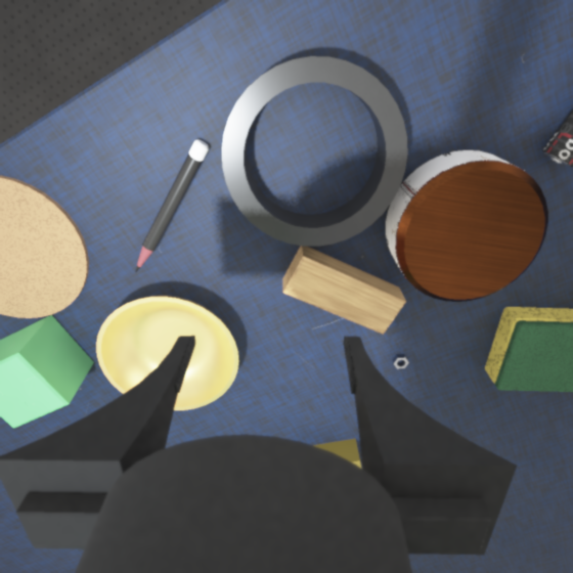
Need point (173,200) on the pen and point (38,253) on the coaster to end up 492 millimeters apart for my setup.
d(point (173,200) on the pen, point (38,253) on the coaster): 98 millimeters
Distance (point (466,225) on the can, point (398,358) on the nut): 118 millimeters
